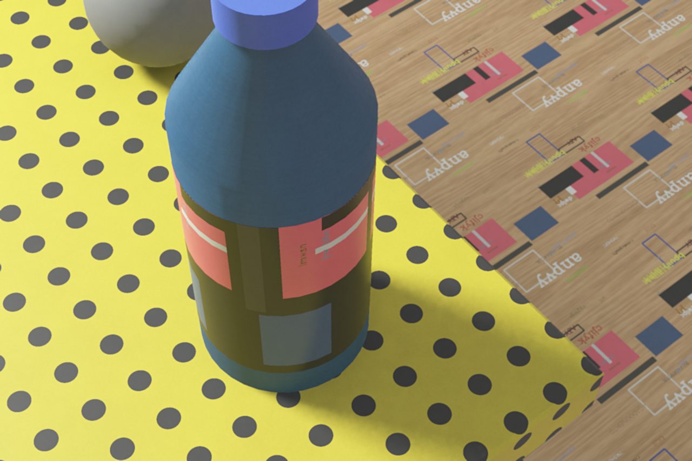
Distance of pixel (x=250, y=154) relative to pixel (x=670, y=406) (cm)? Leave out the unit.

106.3

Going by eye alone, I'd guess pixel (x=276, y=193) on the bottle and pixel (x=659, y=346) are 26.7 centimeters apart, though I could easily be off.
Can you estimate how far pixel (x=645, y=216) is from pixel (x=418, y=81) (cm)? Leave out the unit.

35.4

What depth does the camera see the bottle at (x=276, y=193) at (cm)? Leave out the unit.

34.9

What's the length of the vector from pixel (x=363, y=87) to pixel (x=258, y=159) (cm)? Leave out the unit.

4.2

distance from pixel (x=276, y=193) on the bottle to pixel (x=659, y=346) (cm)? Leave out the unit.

108.5

